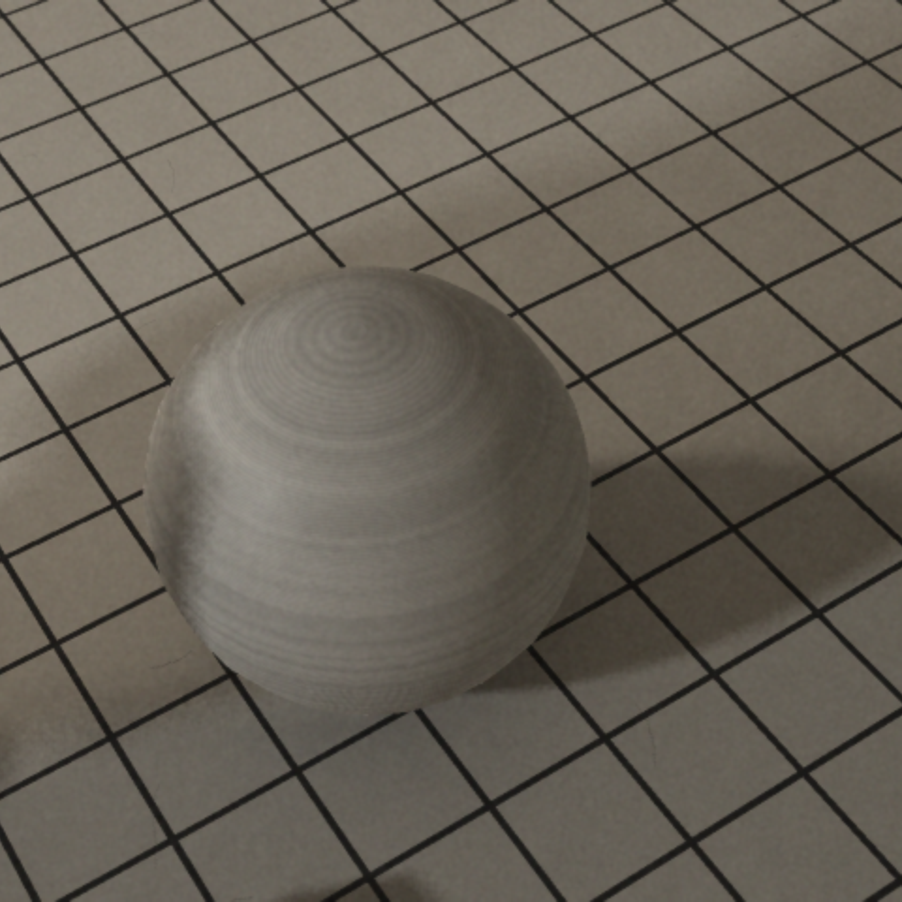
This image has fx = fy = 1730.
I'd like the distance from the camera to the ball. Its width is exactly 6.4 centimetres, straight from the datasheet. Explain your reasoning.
True size = 6.4 cm (your figure)
Opposite edges: (167, 390), (566, 589)
Apparent size = sqrt((566 - 167)^2 + (589 - 390)^2) = 446 px
Distance from the camera = focal length * true size / apparent size = 1730 * 6.4 / 446 = 24.8 cm
